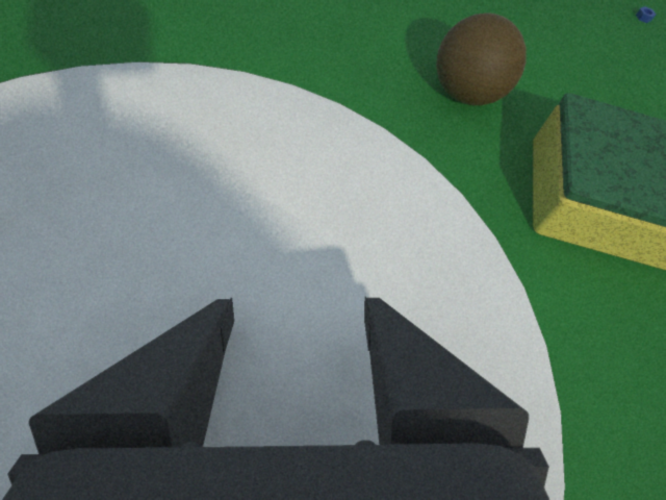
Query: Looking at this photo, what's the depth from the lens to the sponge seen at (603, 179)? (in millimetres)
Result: 203 mm
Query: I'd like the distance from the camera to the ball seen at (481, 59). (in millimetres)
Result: 229 mm
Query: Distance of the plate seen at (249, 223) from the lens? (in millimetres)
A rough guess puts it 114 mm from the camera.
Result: 197 mm
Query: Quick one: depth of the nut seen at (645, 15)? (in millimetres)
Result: 335 mm
